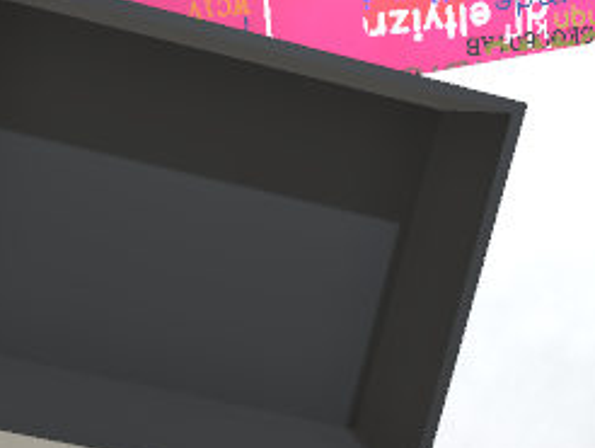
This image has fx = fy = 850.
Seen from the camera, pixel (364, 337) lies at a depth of 482 mm.
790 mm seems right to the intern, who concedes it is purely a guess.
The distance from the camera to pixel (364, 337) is 482 mm.
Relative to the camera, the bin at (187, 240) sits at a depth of 453 mm.
